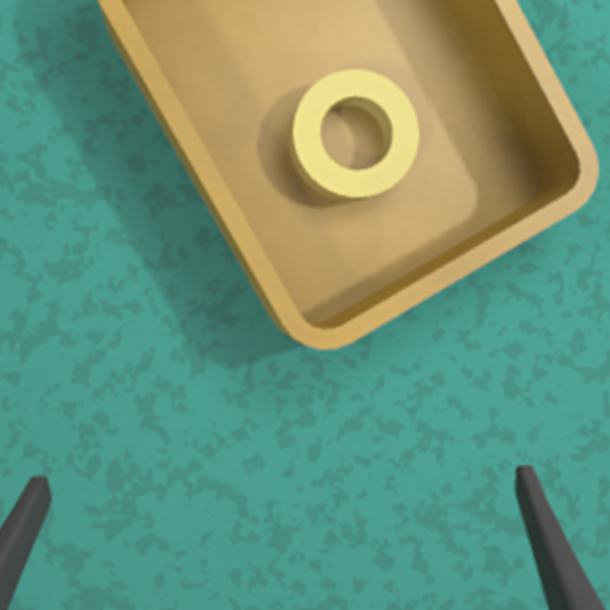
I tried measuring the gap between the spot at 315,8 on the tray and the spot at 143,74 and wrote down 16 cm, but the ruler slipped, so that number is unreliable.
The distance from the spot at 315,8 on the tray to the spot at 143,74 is 10 cm.
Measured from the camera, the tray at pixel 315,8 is 40 cm away.
